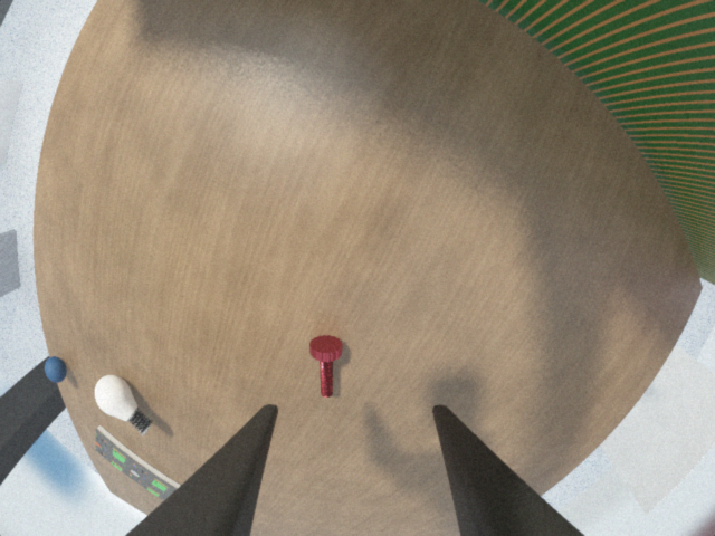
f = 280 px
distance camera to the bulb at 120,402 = 19.9cm
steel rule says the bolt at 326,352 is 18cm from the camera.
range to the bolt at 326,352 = 18cm
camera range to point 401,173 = 16.6cm
